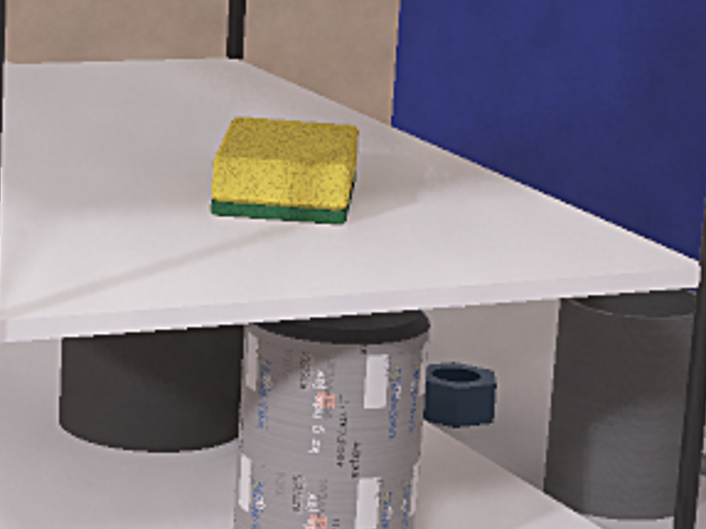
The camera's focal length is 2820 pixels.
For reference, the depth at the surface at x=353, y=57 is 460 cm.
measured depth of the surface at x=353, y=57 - 460 cm
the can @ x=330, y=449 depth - 102.3 cm
